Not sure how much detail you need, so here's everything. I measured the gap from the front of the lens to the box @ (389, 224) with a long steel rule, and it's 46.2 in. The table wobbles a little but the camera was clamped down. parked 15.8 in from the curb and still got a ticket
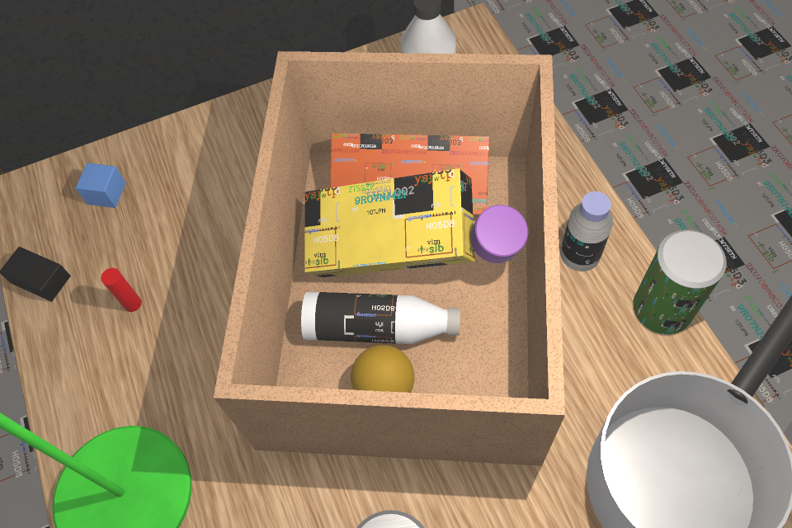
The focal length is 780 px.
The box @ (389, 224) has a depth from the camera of 46.2 in.
